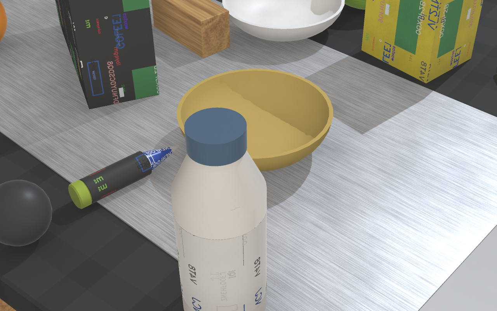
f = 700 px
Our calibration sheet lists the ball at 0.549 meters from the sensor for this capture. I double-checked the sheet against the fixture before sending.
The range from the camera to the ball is 0.549 meters.
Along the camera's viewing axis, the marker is 0.616 meters out.
